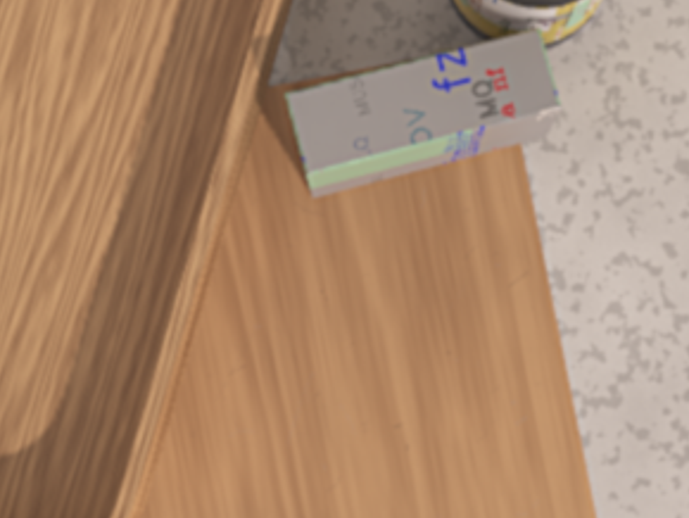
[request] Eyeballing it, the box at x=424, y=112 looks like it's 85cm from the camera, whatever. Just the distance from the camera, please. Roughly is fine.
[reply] In camera coordinates, the box at x=424, y=112 has a depth of 74cm.
